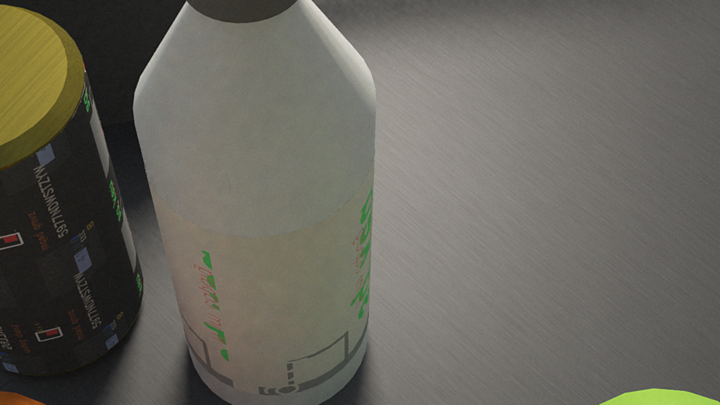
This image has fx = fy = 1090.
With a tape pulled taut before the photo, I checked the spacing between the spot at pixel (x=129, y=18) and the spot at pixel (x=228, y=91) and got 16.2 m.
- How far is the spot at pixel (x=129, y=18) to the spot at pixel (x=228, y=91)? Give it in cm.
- I think there's been a mix-up: it looks like 16.2 cm, not 16.2 m.
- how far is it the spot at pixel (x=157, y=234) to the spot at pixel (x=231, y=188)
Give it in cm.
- 15.6 cm
